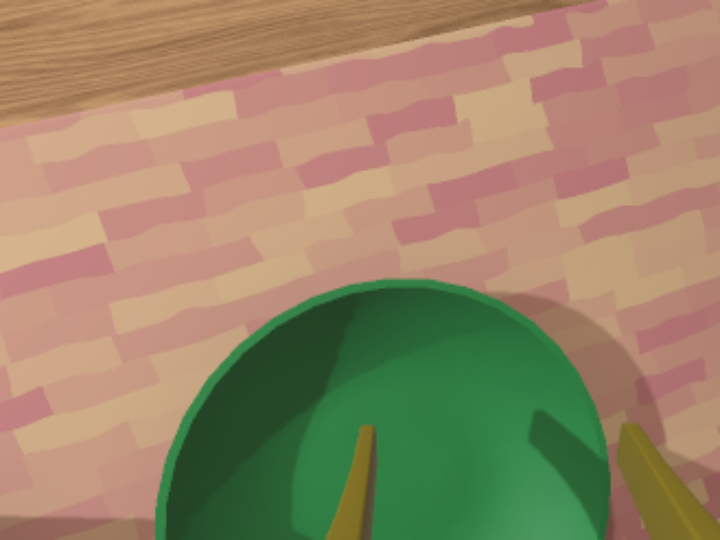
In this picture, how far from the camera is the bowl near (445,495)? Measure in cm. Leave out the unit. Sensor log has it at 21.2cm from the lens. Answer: 21.2
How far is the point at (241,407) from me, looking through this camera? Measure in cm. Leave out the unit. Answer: 19.1
